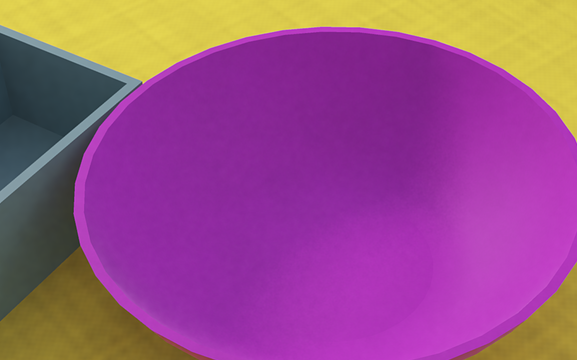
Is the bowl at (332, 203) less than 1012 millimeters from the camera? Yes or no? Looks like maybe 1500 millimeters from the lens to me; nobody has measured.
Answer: Yes.
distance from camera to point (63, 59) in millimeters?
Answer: I'd say 410 millimeters.
